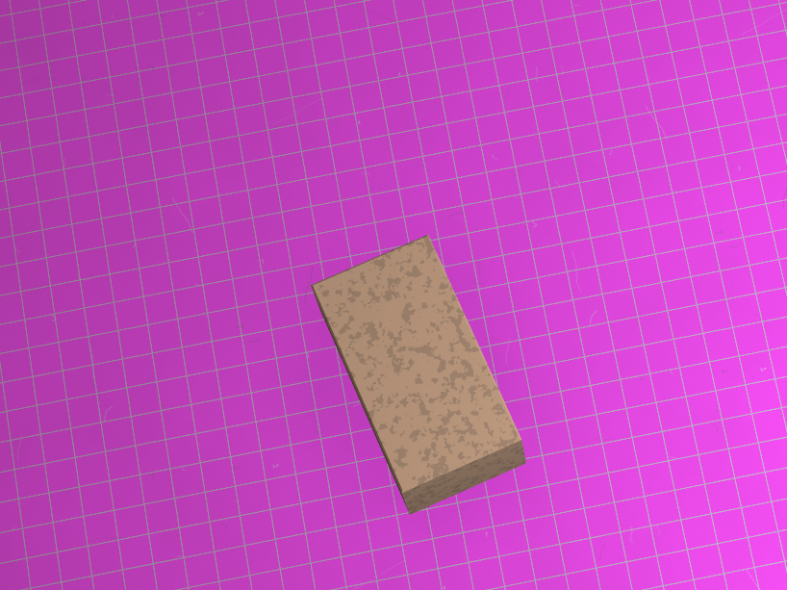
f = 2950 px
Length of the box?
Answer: I'd say 0.11m.
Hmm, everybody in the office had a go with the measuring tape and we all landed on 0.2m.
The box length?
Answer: 0.2m end to end.
